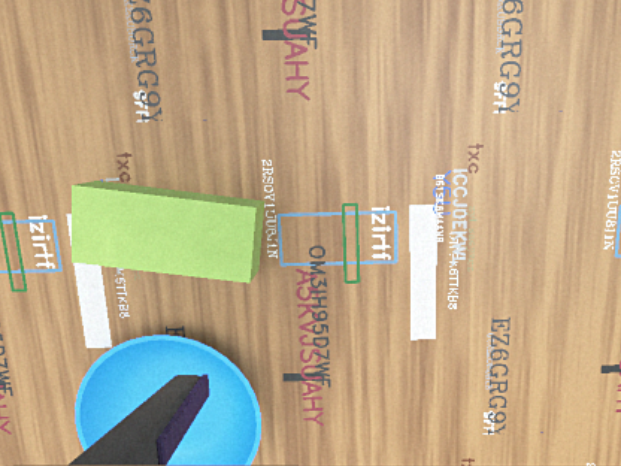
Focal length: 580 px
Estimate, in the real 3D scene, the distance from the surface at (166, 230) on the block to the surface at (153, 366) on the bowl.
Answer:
It's about 98 mm.
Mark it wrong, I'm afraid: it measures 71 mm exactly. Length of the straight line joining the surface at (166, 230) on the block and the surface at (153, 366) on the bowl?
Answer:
I get 71 mm.
